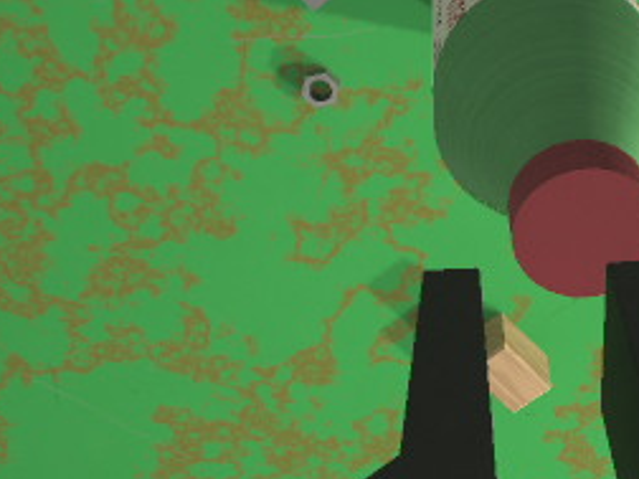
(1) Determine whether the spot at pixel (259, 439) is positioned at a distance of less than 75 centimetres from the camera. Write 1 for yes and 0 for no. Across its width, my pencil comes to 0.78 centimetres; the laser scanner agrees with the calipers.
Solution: 1.
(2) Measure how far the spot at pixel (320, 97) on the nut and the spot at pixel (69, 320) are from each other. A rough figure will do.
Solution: About 16 centimetres.
